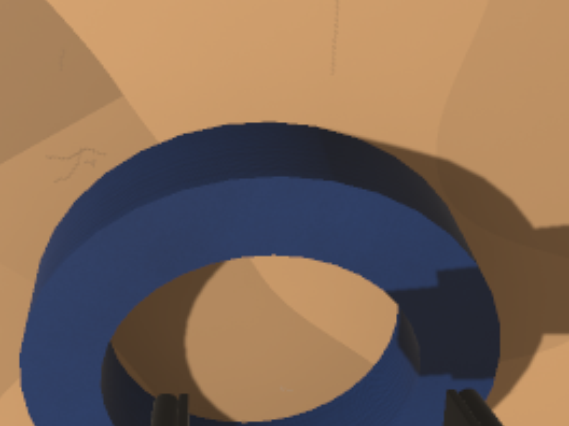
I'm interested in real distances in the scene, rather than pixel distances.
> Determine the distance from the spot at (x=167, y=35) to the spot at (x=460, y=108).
6.5 centimeters
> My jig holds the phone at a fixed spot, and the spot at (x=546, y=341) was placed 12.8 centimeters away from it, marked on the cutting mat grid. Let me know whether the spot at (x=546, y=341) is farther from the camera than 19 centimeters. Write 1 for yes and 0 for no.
0
